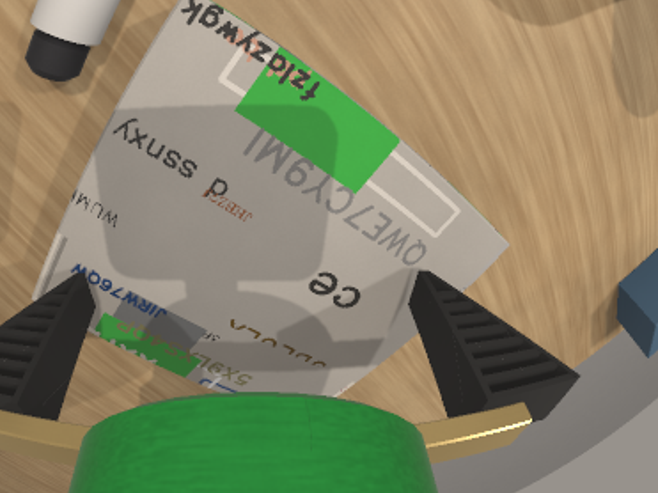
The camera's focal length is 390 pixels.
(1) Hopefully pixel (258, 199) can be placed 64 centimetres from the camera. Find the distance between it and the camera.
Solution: 10 centimetres
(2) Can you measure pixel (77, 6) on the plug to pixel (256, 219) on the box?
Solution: 7.5 centimetres
